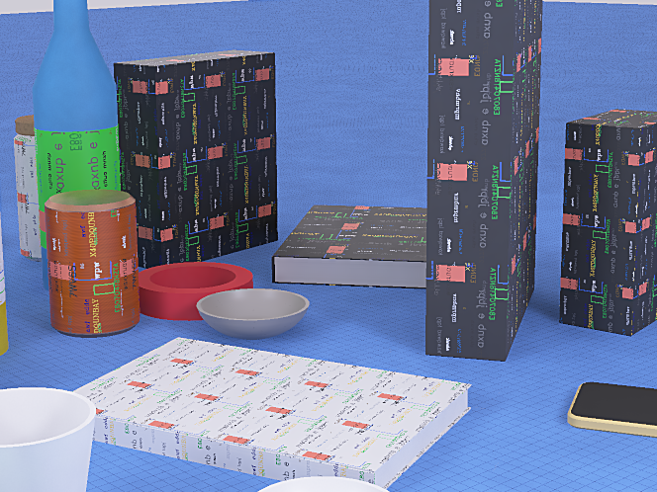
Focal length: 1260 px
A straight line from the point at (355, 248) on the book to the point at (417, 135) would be 86.9 cm long.
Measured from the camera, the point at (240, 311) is 105.7 cm away.
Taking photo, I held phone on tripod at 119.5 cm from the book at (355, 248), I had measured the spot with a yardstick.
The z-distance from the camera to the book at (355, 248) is 119.5 cm.
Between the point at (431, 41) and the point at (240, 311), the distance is 28.9 cm.
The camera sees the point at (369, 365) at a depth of 95.1 cm.
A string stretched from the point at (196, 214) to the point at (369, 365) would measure 35 cm.
